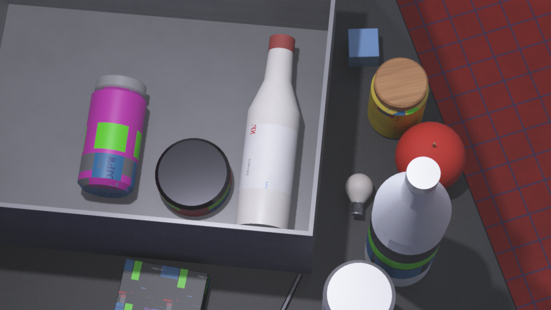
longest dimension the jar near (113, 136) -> 14 centimeters
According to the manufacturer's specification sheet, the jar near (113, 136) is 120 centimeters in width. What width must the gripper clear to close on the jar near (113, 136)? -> It looks closer to 6 centimeters, so I'd double-check that 120 centimeters.
